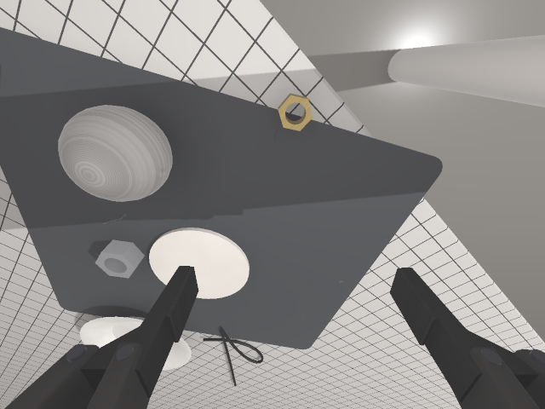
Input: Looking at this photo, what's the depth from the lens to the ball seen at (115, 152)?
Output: Approx. 0.113 meters.
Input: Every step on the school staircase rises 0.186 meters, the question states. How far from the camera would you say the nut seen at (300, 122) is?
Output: Approx. 0.143 meters.
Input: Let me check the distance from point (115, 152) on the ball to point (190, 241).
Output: Approx. 0.112 meters.
